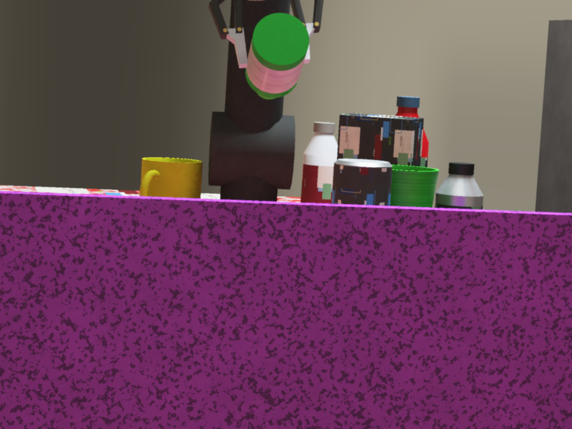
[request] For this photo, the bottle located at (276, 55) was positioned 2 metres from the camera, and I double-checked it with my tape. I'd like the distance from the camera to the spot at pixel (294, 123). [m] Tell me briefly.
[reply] The depth of the spot at pixel (294, 123) is 2.46 metres.
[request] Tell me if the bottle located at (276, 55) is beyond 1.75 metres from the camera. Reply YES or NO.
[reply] YES.
